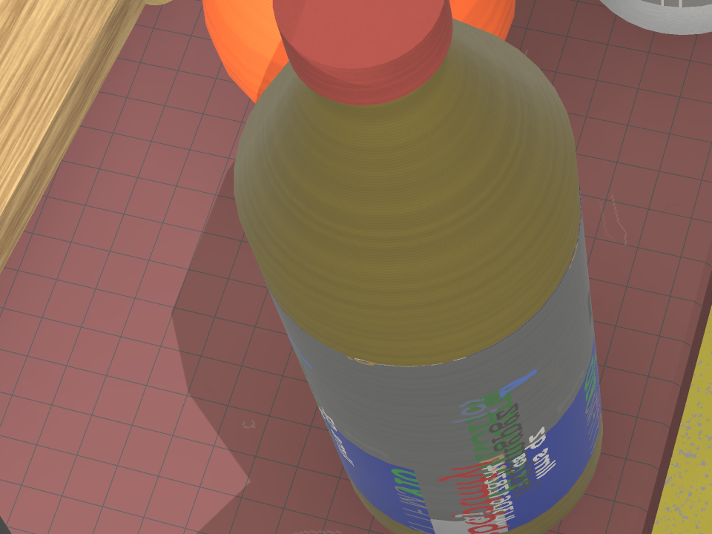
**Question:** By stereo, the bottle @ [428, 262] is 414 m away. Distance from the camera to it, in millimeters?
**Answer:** That 414 m doesn't fit this picture. I'd estimate 414 mm.

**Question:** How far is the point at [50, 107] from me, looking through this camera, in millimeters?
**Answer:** 611 mm or so.

